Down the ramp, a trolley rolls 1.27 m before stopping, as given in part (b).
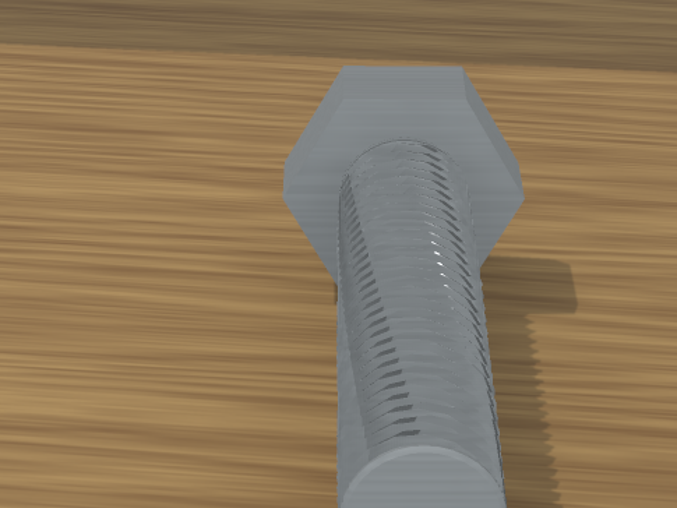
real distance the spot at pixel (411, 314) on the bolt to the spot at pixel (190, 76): 0.17 m.
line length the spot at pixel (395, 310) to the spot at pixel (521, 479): 0.03 m.
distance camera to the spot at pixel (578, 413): 0.37 m.
